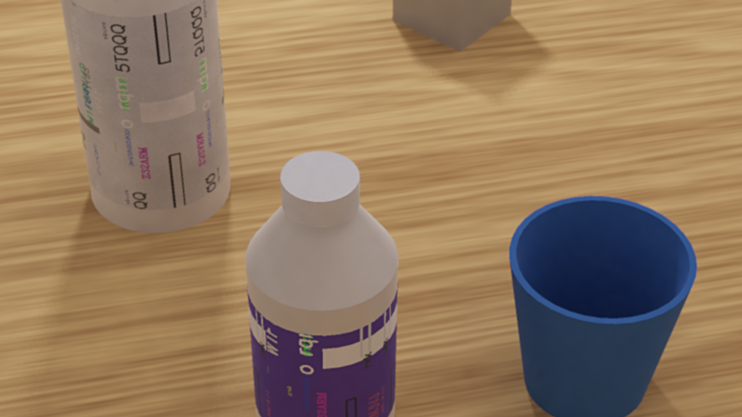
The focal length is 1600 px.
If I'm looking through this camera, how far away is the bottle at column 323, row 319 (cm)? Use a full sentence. The depth of the bottle at column 323, row 319 is 62.2 cm.
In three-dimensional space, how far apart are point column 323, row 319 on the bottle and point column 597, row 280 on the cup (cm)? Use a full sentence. In the real scene, point column 323, row 319 on the bottle and point column 597, row 280 on the cup are separated by 15.7 cm, point to point.
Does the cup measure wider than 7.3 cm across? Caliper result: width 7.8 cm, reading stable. yes
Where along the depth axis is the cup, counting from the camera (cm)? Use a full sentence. The range from the camera to the cup is 79.1 cm.
